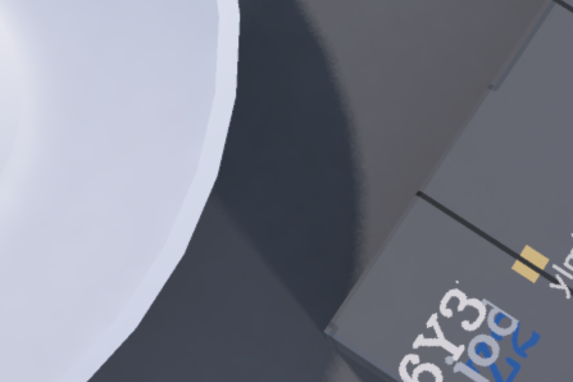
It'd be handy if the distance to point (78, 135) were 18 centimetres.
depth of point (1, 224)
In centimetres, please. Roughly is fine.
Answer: Approx. 24 centimetres.
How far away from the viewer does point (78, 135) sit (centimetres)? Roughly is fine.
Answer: Approx. 24 centimetres.
